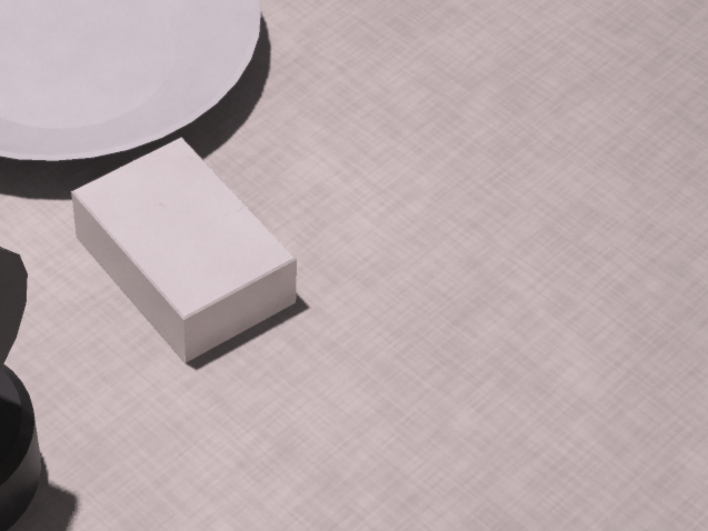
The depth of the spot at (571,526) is 27.5 inches.
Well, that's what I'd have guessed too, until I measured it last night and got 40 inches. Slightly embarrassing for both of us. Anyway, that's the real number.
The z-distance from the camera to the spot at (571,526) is 40 inches.
